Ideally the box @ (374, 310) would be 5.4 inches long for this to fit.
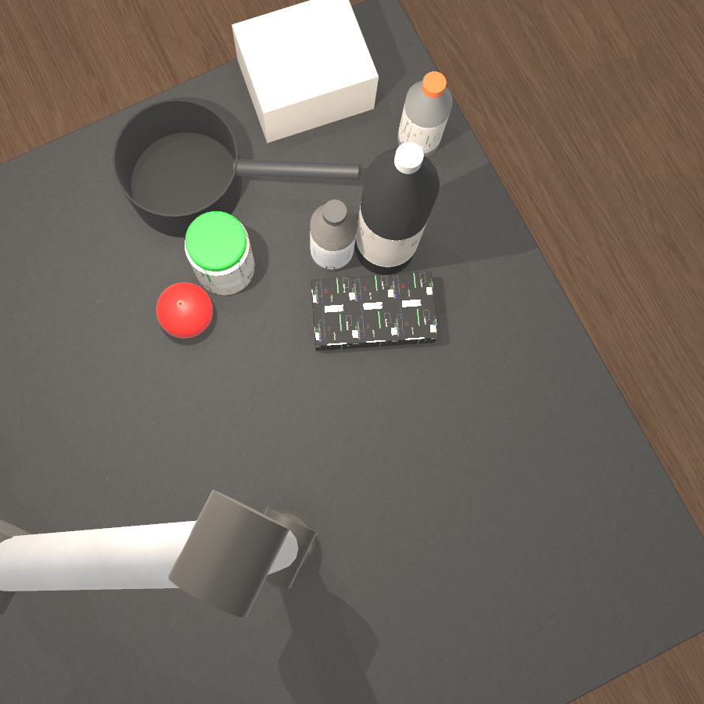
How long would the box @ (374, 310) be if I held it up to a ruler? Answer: The overall length of the box @ (374, 310) works out to 6.6 inches.
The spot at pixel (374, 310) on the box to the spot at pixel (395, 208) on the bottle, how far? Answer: Between the spot at pixel (374, 310) on the box and the spot at pixel (395, 208) on the bottle, the distance is 8.7 inches.
